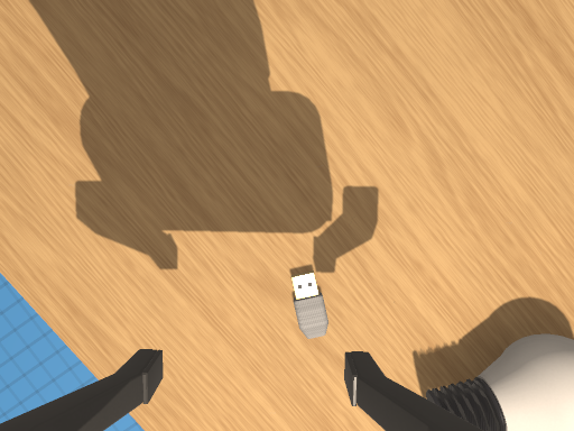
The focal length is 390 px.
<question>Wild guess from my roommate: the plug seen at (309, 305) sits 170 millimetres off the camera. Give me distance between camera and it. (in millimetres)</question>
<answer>195</answer>
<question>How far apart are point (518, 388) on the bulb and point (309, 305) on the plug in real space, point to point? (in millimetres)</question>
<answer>97</answer>
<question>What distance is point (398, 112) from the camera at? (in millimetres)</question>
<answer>196</answer>
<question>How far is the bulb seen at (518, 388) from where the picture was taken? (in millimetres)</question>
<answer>170</answer>
